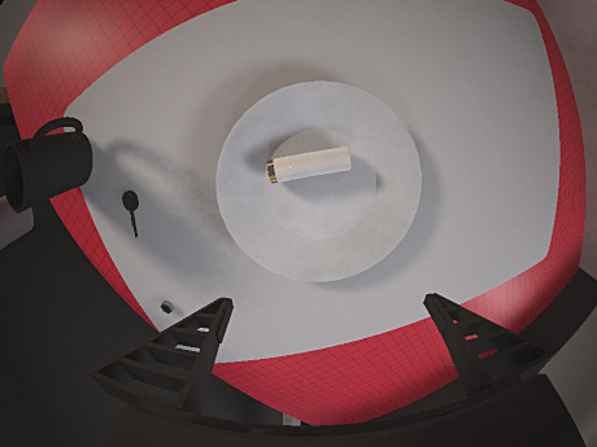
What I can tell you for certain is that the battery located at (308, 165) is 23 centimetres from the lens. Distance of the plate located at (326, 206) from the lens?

About 27.3 centimetres.

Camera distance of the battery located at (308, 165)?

23 centimetres.

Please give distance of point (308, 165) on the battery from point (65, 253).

About 67 centimetres.

